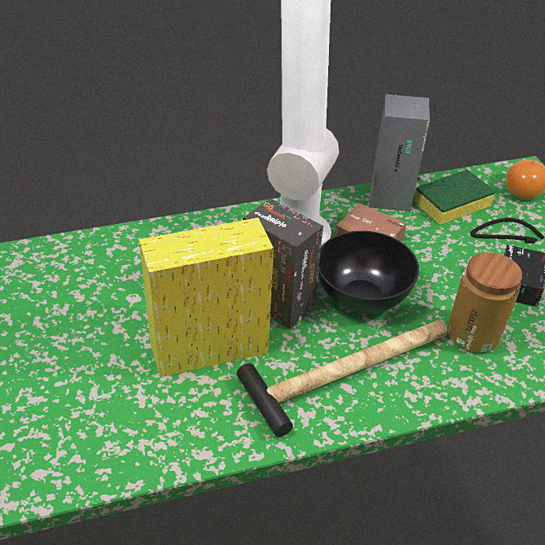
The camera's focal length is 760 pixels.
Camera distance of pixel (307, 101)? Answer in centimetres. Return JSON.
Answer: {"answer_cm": 104.3}
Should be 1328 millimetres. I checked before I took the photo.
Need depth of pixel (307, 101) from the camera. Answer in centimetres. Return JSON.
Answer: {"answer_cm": 132.8}
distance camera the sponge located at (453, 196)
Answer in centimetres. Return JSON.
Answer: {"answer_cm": 167}
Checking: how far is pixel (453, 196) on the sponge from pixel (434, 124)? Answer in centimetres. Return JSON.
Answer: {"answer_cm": 232.2}
